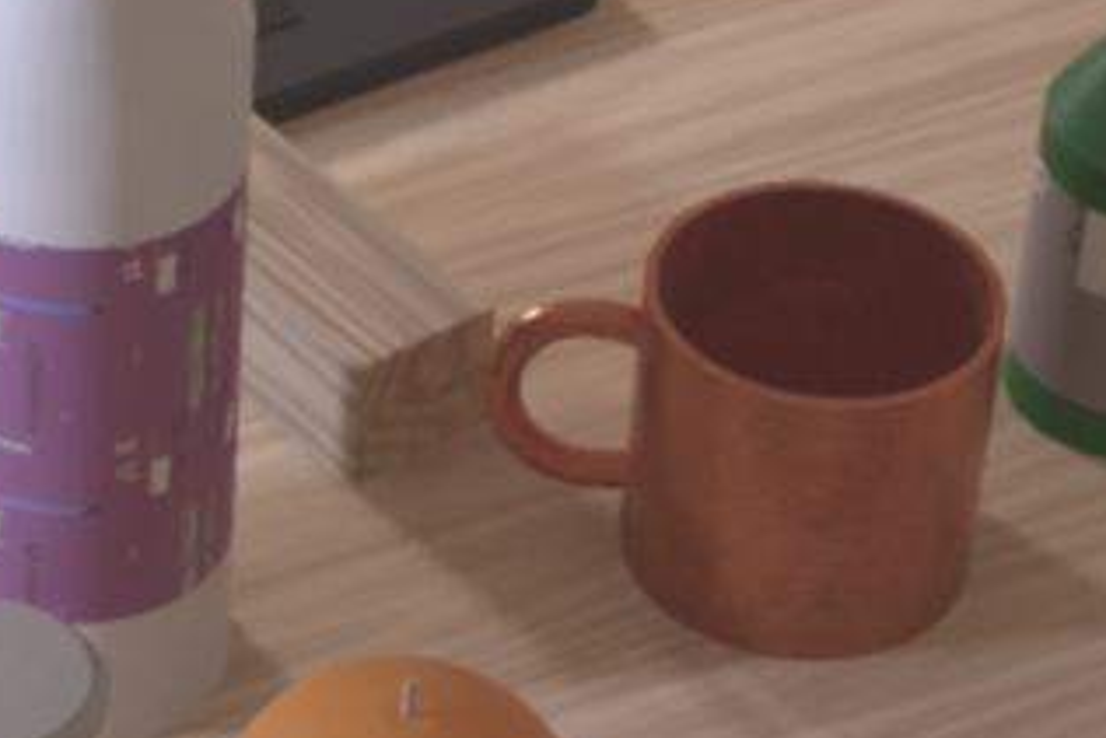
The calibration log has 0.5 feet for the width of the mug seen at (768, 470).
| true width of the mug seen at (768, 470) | 0.5 feet |
